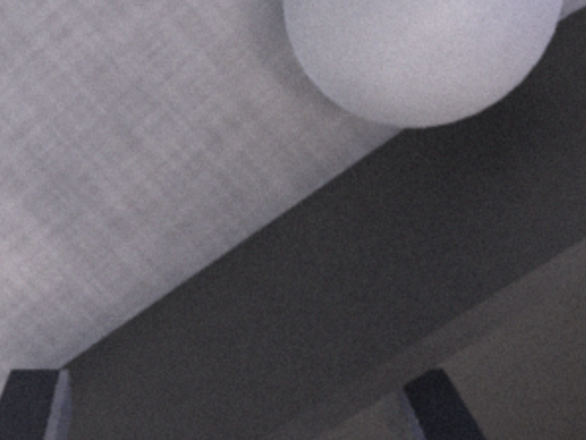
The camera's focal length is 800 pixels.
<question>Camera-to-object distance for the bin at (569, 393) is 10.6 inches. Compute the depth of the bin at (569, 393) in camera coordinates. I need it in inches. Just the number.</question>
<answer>10.6</answer>
